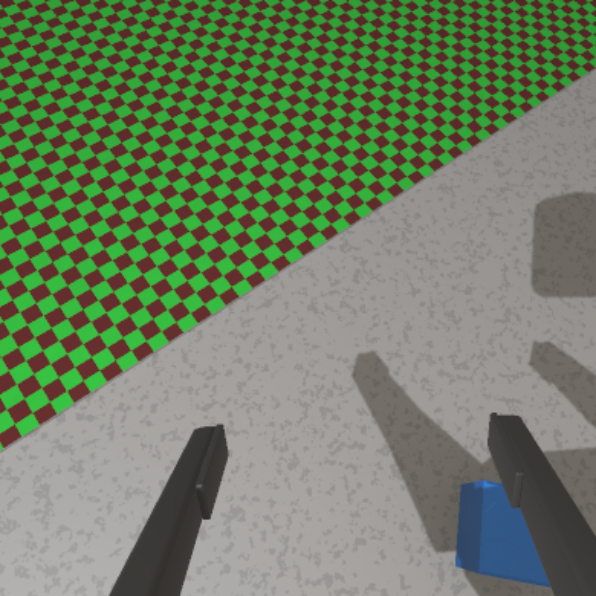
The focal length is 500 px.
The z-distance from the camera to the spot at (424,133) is 118.7 centimetres.
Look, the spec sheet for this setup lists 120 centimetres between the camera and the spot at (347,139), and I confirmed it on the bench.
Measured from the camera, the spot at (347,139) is 120 centimetres away.
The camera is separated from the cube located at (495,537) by 17.5 centimetres.
